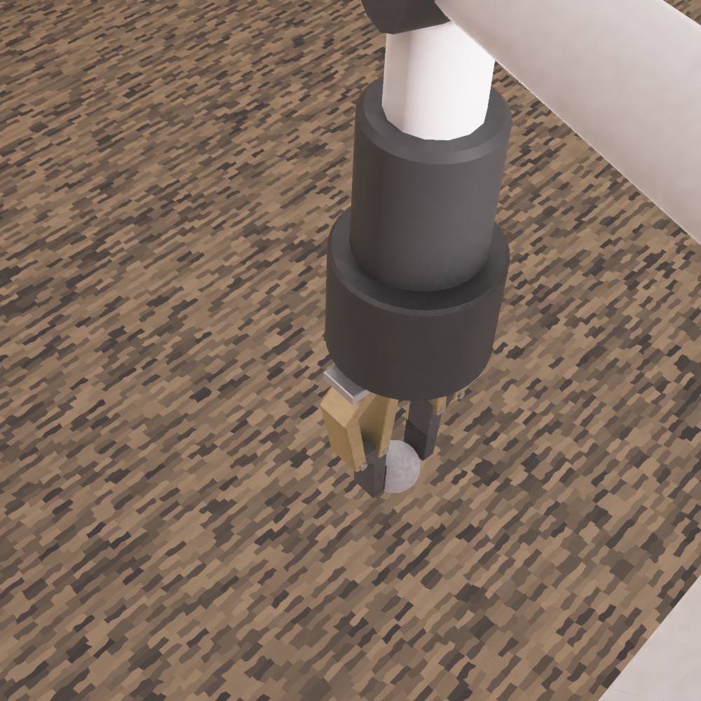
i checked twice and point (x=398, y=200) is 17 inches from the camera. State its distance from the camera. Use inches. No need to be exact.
17 inches

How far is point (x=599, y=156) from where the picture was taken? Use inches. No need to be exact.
97 inches

